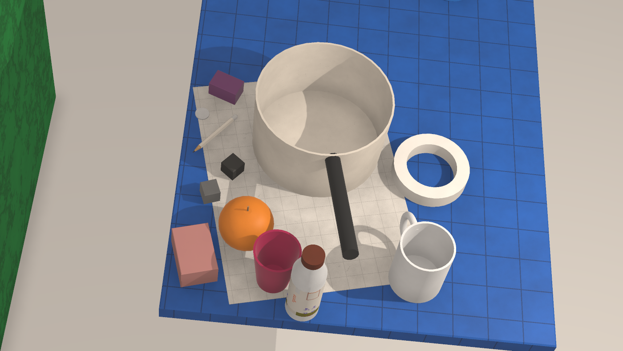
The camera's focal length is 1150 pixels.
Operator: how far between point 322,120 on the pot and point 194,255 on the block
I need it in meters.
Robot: 0.32
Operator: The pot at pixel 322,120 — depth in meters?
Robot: 1.75
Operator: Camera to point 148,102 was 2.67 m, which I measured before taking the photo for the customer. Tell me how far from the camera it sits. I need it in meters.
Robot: 2.67
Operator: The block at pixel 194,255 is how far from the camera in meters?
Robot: 1.58
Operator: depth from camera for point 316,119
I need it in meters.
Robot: 1.76
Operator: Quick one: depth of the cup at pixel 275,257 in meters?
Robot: 1.61
